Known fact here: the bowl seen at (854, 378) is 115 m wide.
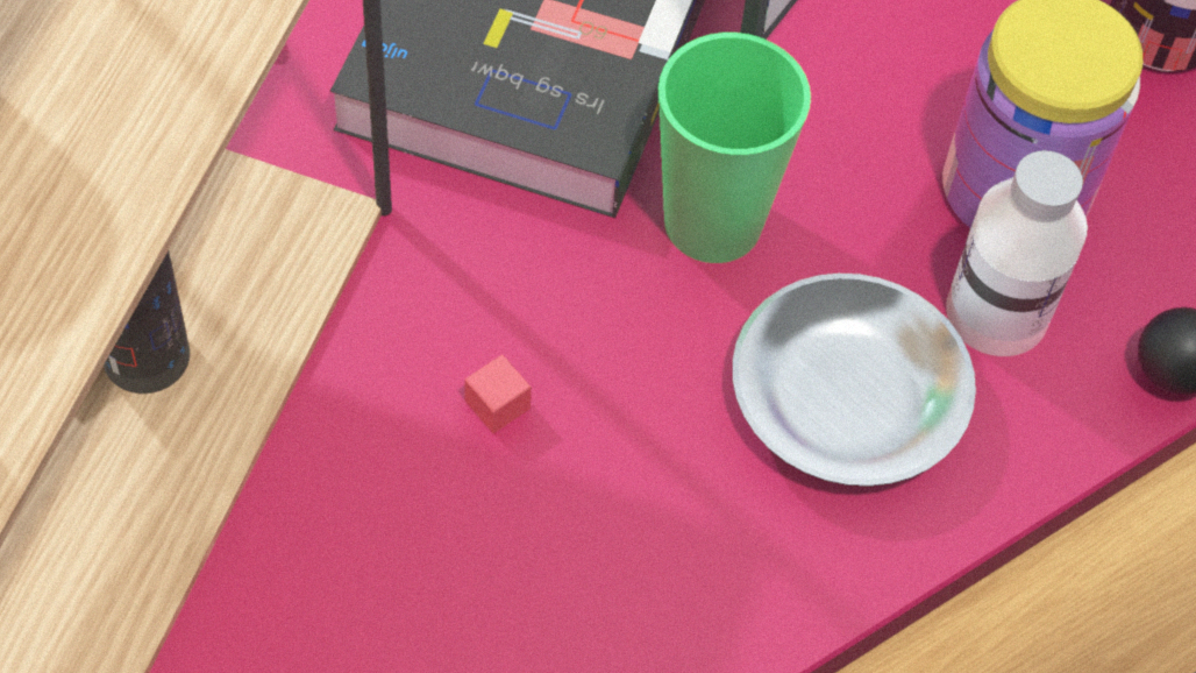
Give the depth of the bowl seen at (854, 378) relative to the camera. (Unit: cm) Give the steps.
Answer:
115 m can't be right, so I'll go by the picture.
True size: about 11.5 cm
Opposite edges: (739, 337), (968, 420)
Size in pixels = sqrt((968 - 739)^2 + (420 - 337)^2) = 244 px
Focal length: about 2200 px
Depth = focal length * true size / size in pixels = 2200 * 11.5 / 244 = 103.7 cm
